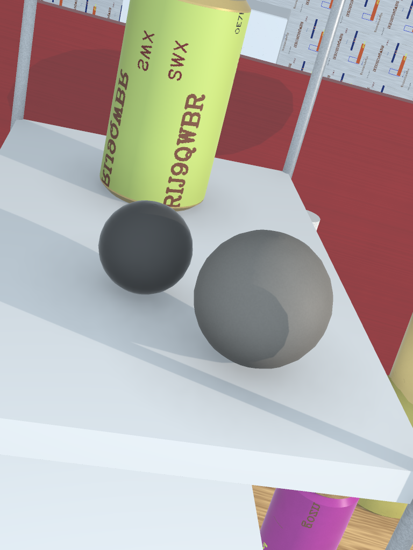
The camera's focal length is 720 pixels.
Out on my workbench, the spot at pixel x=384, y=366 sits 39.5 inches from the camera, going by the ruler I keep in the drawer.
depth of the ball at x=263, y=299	10.4 inches
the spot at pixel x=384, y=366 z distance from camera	39.5 inches
